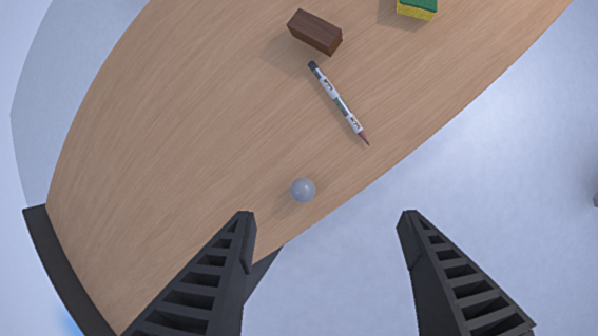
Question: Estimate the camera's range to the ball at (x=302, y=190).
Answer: Roughly 32.1 centimeters.

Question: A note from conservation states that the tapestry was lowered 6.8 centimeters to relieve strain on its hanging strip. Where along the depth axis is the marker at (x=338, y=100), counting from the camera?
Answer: I'd say 32.2 centimeters.

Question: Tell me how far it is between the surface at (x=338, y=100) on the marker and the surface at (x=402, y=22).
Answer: That's roughly 16.6 centimeters.

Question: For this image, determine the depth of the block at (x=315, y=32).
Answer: Looks like 28.9 centimeters.

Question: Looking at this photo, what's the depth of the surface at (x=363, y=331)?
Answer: The camera is 123.4 centimeters from the surface at (x=363, y=331).

